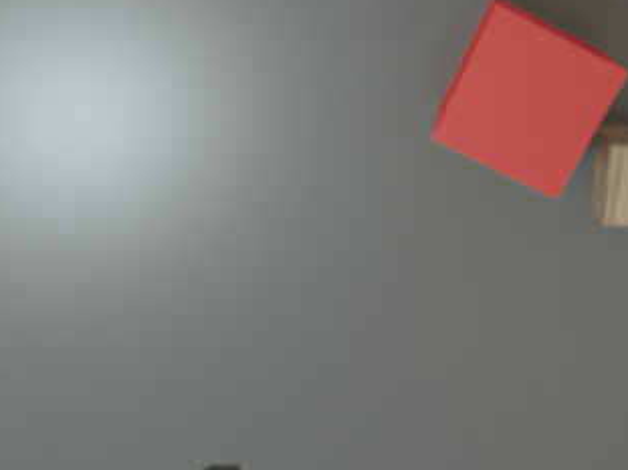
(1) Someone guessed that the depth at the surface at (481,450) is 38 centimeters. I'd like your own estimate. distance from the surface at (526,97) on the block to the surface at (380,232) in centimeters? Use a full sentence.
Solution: As the crow flies, the surface at (526,97) on the block to the surface at (380,232) is 11.9 centimeters.
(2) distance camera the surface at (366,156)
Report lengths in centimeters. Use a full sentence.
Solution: The distance from the camera to the surface at (366,156) is 37 centimeters.
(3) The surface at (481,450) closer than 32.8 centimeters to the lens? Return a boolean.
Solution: False
